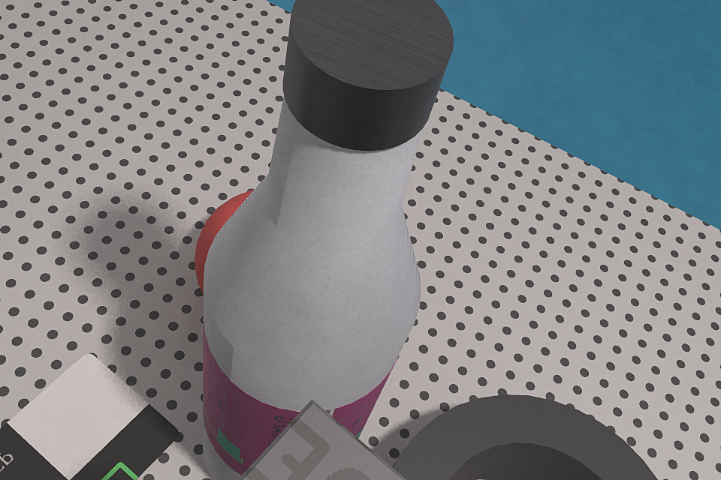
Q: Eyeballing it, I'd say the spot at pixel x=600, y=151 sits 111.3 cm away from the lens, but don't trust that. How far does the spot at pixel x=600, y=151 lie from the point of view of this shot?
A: 151.1 cm
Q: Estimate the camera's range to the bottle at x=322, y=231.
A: 17.9 cm
